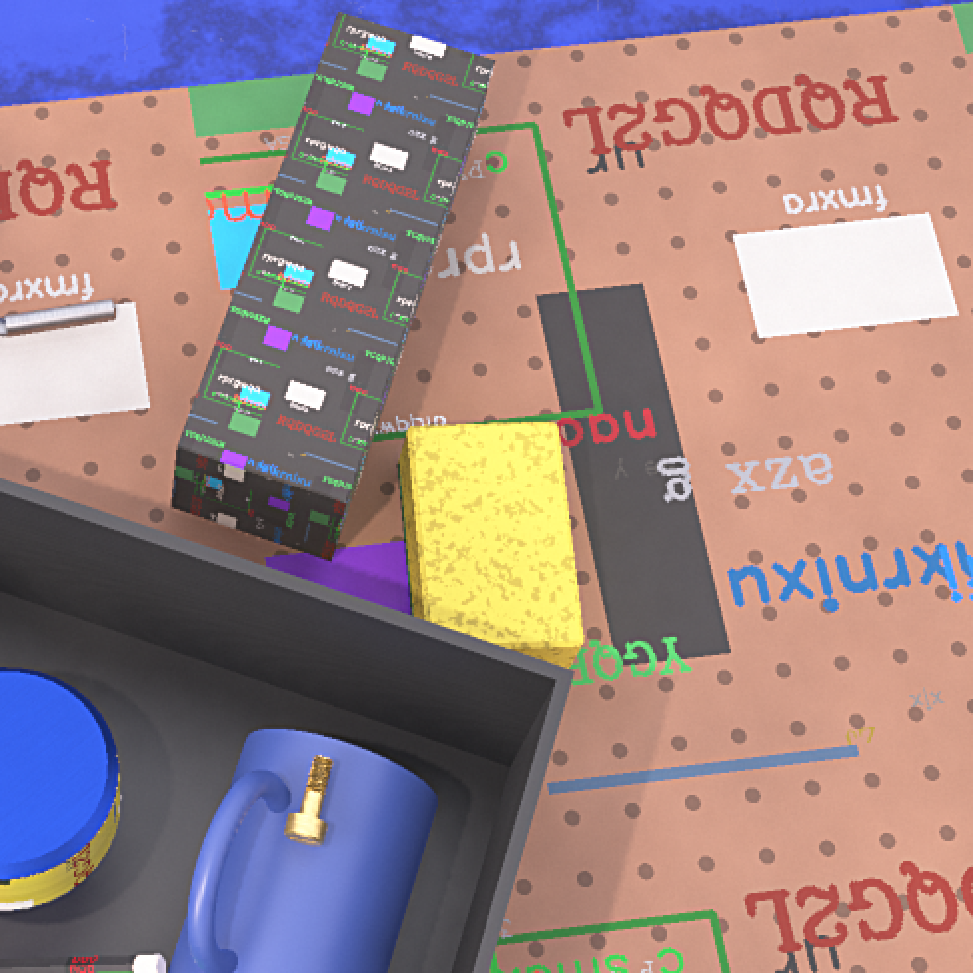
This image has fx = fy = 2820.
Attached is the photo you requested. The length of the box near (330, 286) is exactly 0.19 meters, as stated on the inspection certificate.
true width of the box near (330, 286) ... 0.06 meters.
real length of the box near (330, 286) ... 0.19 meters.
